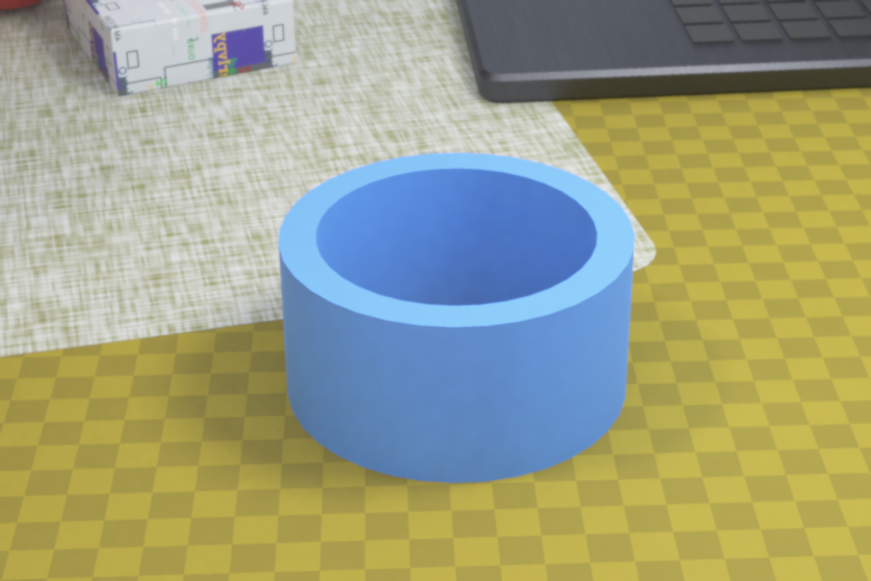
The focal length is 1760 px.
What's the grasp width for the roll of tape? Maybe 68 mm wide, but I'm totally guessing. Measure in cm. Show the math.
Distance ≈ 46.8 cm
Edges: (283, 318), (629, 318)
Apparent span = 629 − 283 = 346 px
Real span = distance × apparent span / focal length = 46.8 × 346 / 1760 = 9.2 cm
